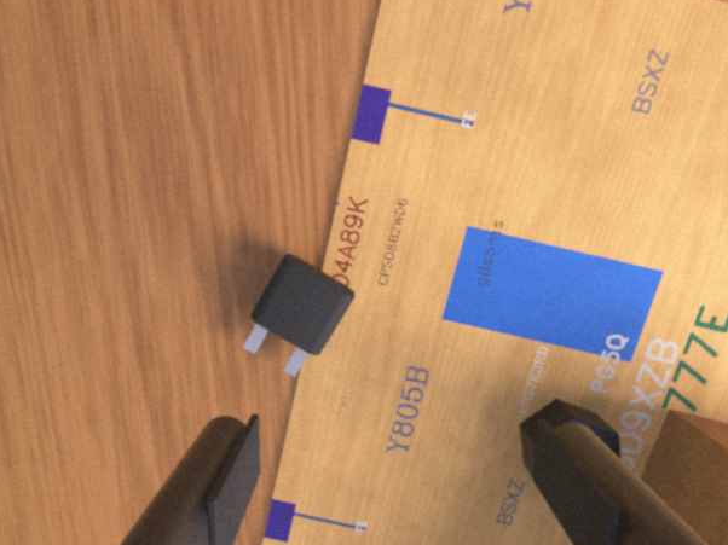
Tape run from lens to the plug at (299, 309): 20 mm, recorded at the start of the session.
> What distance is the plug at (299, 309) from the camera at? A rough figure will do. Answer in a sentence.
It looks closer to 20 centimeters, so I'd double-check that 20 mm.
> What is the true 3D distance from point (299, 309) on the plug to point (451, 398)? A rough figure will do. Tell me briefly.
Just about 9 centimeters.
